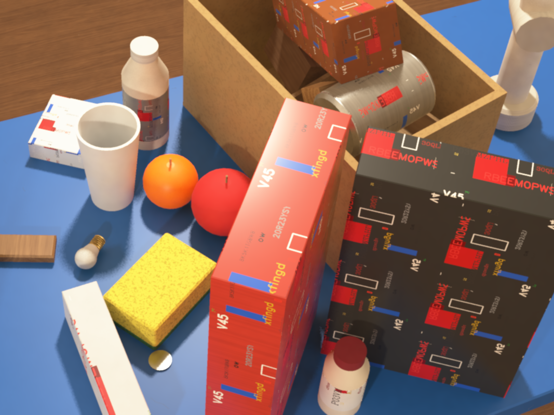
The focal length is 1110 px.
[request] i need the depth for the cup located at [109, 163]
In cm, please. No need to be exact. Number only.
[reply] 115
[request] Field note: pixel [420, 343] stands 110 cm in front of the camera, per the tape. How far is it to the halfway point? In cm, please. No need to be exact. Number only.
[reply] 55
